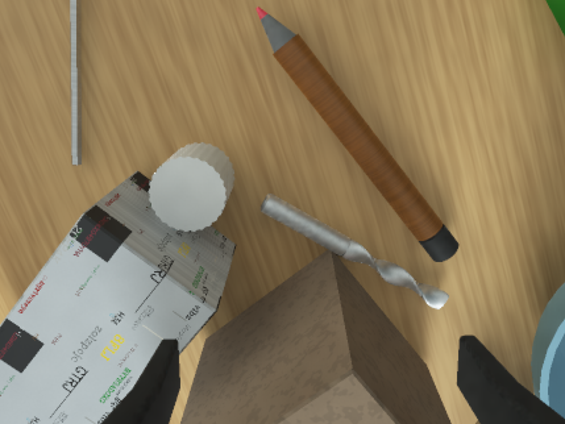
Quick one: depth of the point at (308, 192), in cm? 23 centimeters
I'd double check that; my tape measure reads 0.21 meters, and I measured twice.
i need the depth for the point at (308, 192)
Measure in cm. 21 centimeters
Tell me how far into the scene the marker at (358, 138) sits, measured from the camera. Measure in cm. 19.2 centimeters
